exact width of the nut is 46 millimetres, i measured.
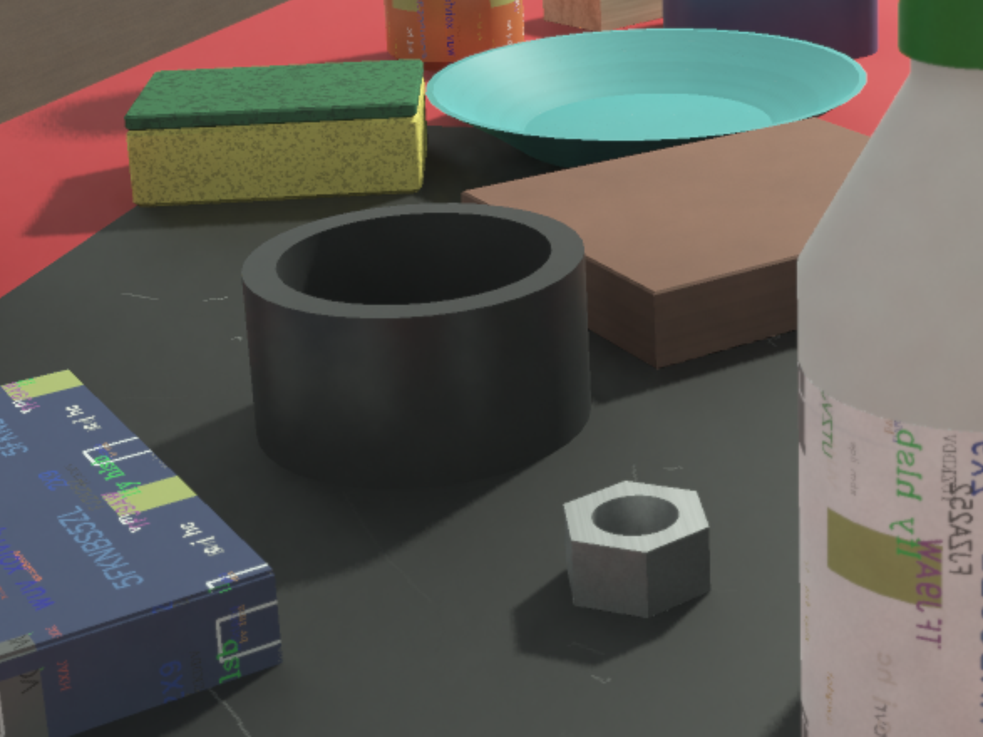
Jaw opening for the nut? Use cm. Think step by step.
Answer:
Real size ≈ 4.6 cm, as given
No estimate is needed, so the answer is 4.6 cm.
